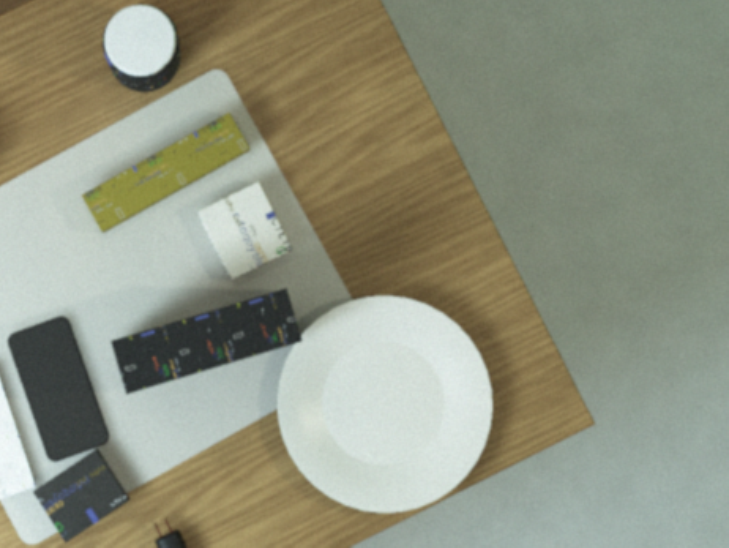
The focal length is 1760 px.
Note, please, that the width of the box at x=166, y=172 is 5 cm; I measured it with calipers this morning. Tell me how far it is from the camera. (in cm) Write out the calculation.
True size ~ 5.0 cm, as given
Endpoints: (155, 153), (176, 190)
Size in the image = sqrt((176 - 155)**2 + (190 - 153)**2) = 43 px
Depth = focal length * true size / size in the image = 1760 * 5.0 / 43 = 204.7 cm
